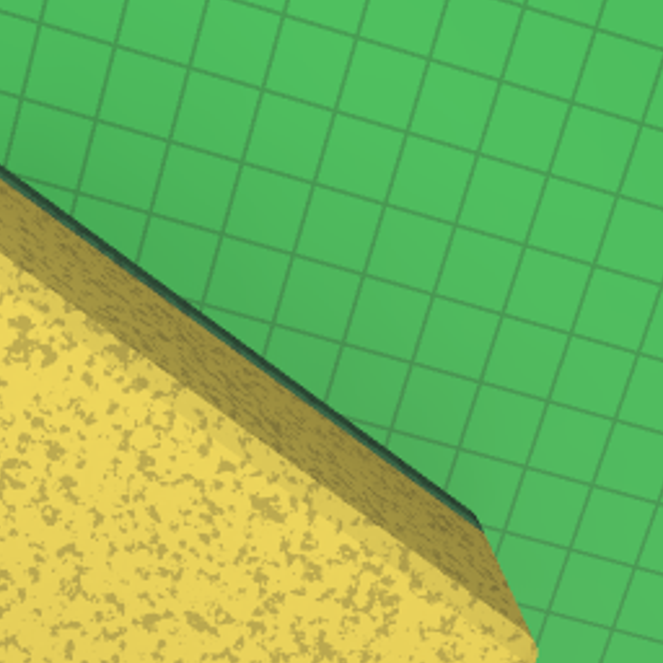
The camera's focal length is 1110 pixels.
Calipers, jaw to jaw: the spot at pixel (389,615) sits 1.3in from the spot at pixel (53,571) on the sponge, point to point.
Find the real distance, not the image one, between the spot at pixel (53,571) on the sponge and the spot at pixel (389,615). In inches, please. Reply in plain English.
In the real scene, the spot at pixel (53,571) on the sponge and the spot at pixel (389,615) are separated by 1.3in, point to point.
